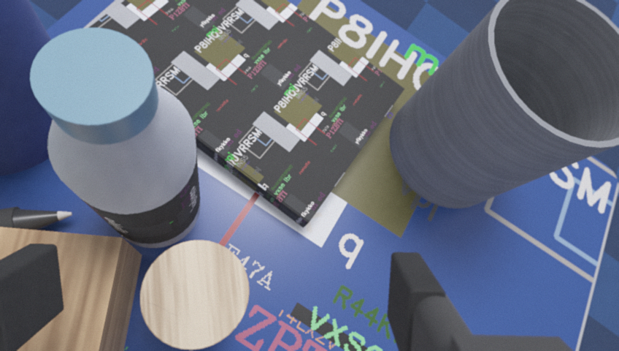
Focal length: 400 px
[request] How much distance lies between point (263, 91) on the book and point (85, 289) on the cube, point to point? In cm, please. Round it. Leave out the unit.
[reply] 15
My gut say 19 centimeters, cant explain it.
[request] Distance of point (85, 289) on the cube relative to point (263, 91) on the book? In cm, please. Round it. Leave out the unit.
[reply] 15
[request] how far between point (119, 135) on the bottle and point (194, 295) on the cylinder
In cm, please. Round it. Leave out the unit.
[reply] 7
